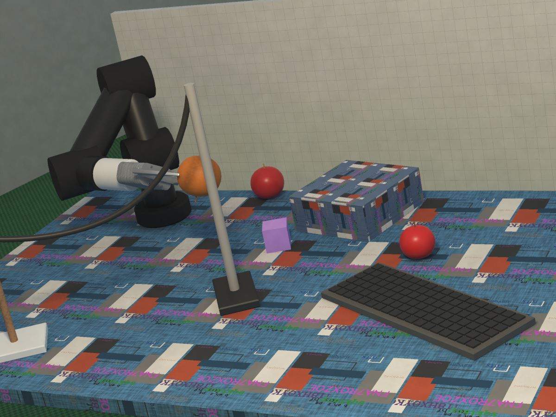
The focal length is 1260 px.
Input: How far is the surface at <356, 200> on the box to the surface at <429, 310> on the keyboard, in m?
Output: roughly 0.38 meters
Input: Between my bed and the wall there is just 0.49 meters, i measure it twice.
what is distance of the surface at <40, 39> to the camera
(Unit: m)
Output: About 5.23 meters.
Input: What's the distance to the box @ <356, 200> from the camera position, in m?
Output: Depth: 2.28 meters.
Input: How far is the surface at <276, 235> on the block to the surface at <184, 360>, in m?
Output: That's roughly 0.39 meters.
